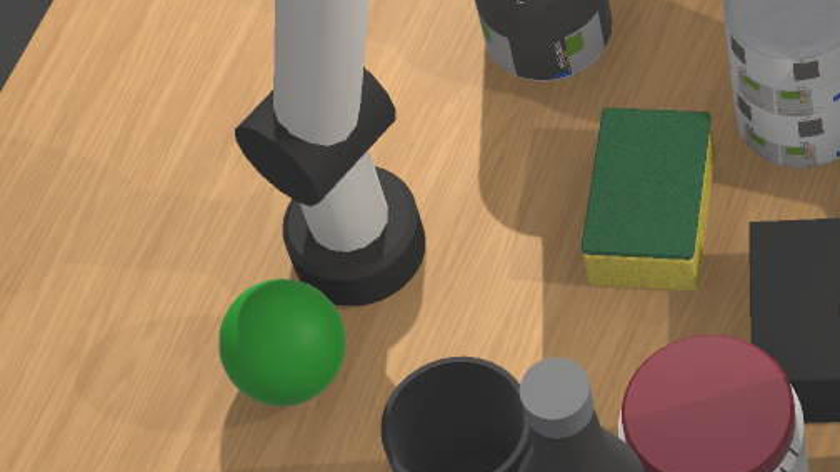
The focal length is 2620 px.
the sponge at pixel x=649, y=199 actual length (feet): 0.3
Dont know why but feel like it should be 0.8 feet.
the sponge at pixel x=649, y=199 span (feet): 0.3
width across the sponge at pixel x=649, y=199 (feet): 0.2
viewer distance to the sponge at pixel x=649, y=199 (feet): 4.5
